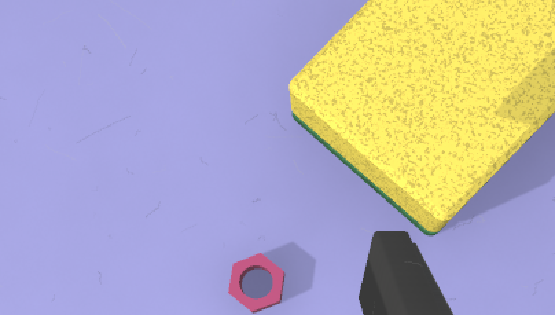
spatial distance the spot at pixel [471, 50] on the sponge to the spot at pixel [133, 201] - 114 millimetres
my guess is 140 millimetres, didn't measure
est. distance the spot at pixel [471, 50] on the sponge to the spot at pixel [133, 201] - 114 millimetres
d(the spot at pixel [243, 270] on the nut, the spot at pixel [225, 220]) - 20 millimetres
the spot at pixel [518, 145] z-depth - 229 millimetres
